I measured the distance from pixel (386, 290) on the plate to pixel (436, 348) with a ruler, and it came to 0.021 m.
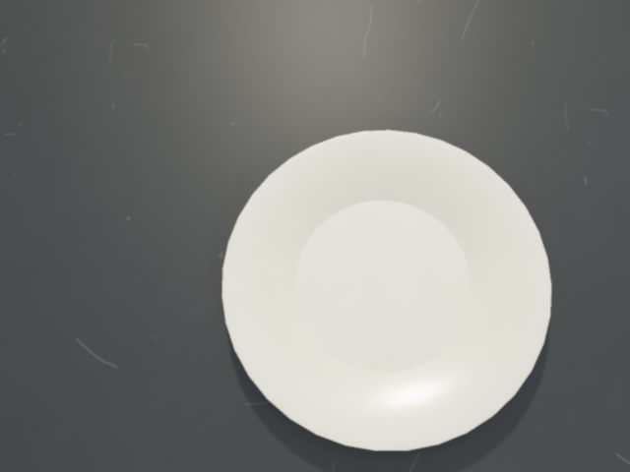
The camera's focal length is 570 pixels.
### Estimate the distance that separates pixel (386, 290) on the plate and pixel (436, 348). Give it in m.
0.021

